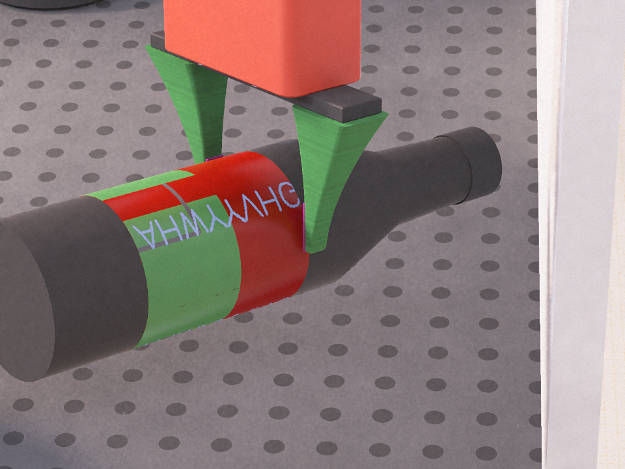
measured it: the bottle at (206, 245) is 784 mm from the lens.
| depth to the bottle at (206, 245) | 784 mm |
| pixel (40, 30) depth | 1231 mm |
